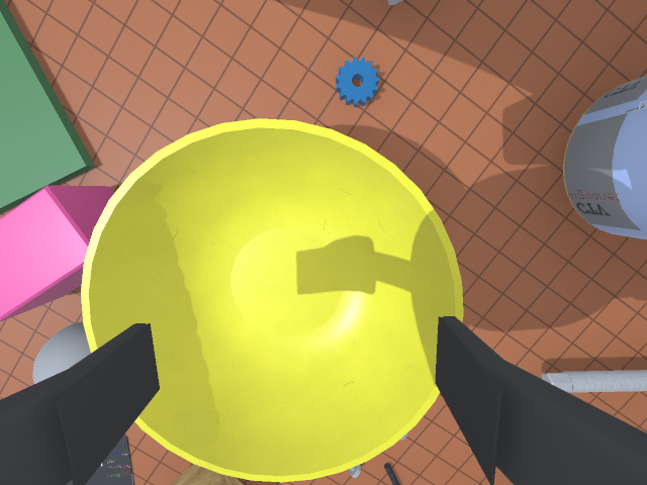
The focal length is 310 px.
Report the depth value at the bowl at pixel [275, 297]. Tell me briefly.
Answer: 164 millimetres or so.
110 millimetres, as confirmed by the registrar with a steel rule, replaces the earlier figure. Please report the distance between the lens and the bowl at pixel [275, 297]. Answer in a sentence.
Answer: It's 110 millimetres.
